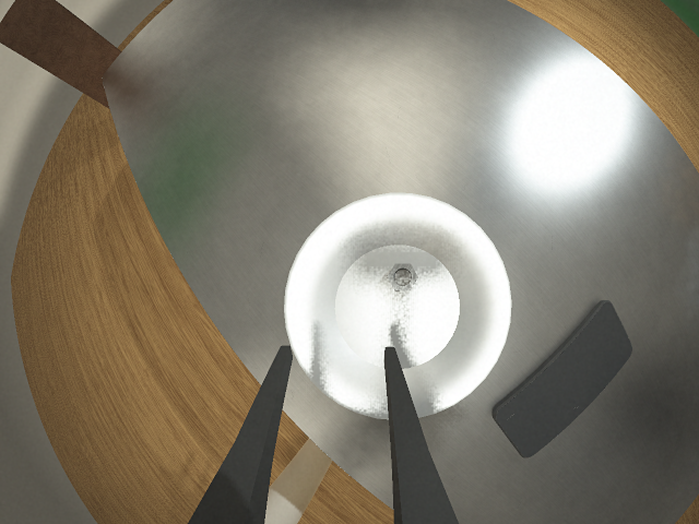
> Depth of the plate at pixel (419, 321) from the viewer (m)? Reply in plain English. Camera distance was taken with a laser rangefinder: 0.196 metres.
The plate at pixel (419, 321) has a depth from the camera of 0.196 metres.
